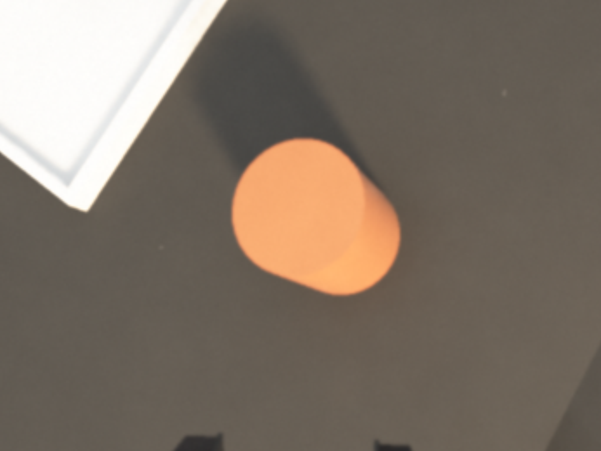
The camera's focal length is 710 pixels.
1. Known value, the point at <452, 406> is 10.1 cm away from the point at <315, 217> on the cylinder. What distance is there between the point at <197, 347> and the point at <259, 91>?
Straight line: 12.7 cm.
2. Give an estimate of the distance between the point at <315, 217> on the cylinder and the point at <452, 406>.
Straight line: 10.1 cm.
